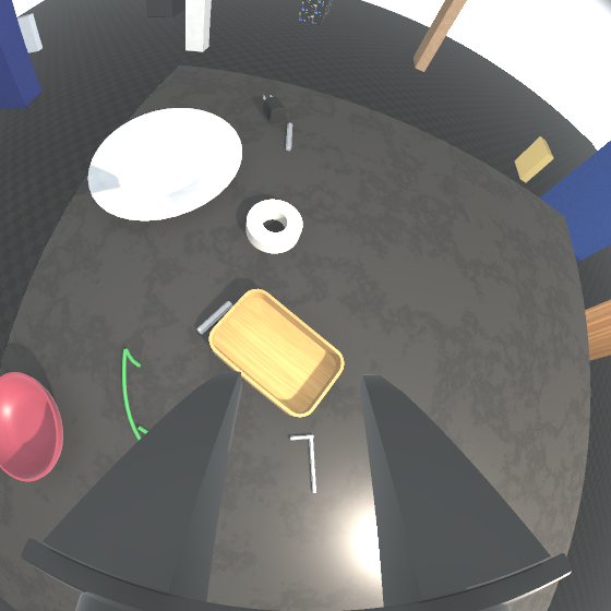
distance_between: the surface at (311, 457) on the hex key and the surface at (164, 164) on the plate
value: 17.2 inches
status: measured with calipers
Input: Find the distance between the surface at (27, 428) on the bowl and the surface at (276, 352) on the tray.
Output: 12.9 inches
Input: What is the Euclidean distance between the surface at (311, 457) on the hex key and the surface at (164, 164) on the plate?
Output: 17.2 inches
